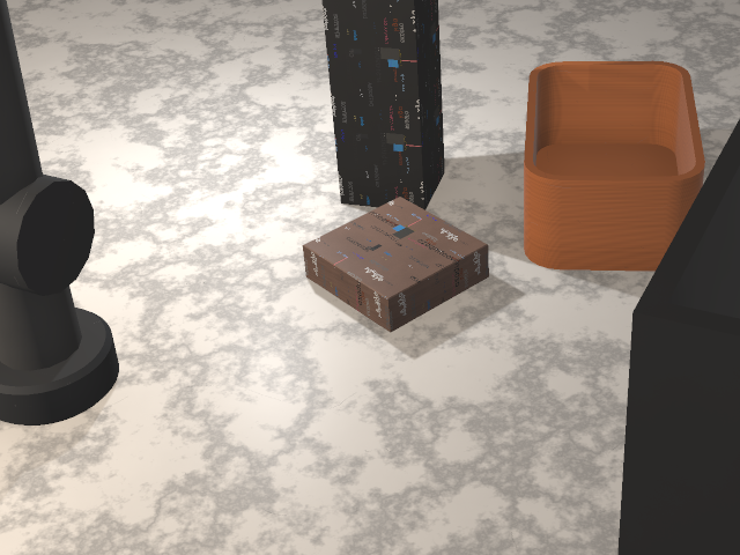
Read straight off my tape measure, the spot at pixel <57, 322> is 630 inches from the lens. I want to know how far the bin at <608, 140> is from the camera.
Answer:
around 45.1 inches
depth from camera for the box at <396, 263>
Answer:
around 37.9 inches
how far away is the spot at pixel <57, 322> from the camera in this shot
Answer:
That 630 inches doesn't fit this picture. I'd estimate 34.2 inches.
